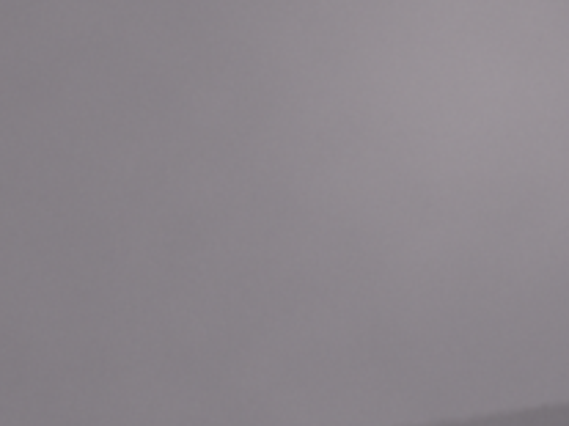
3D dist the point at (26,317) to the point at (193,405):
5 cm
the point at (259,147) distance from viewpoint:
23.1 cm
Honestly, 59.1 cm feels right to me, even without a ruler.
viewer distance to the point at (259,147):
23.1 cm
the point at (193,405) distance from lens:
25.6 cm
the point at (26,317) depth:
24.7 cm
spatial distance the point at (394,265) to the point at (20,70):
10 cm
